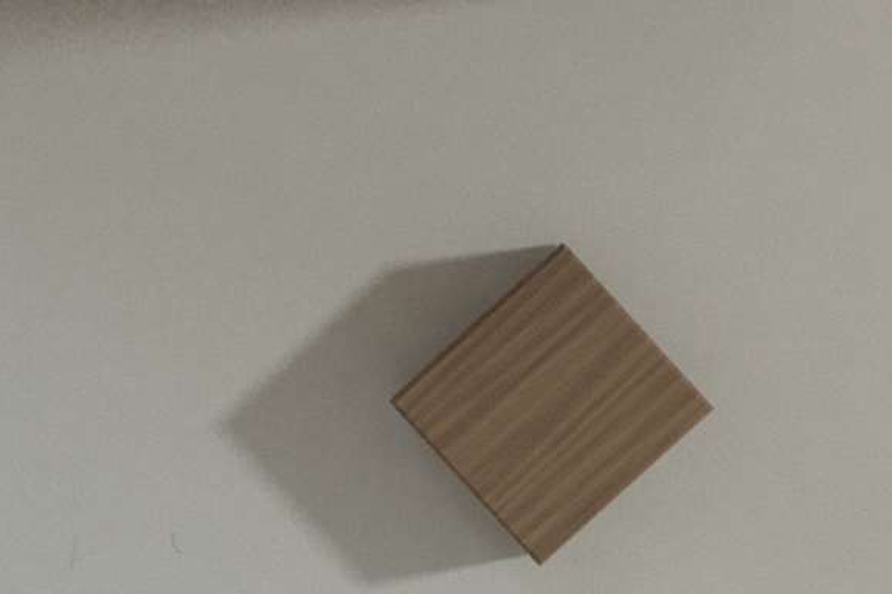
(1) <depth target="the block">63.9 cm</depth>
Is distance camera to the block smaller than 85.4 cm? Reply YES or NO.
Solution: YES
